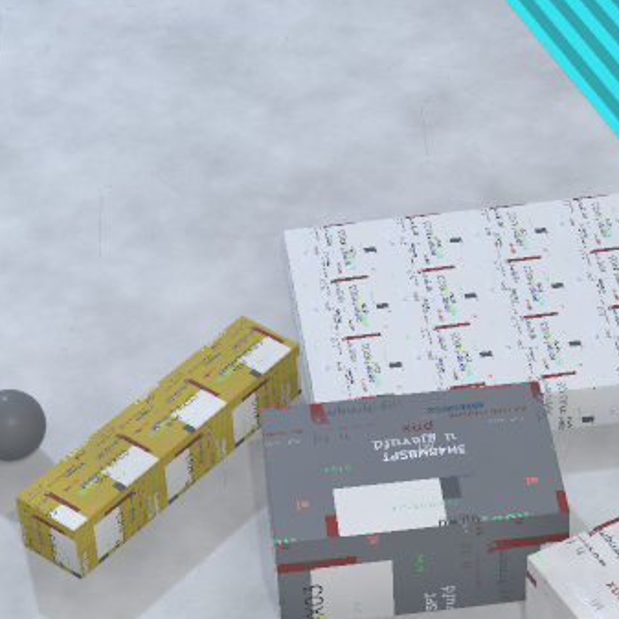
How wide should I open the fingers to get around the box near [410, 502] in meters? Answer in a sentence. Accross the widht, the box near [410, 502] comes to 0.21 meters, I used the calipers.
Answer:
Edge to edge, the box near [410, 502] spans 0.21 meters.
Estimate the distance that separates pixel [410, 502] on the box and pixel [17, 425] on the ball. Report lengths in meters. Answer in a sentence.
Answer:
The straight-line distance between pixel [410, 502] on the box and pixel [17, 425] on the ball is 0.33 meters.
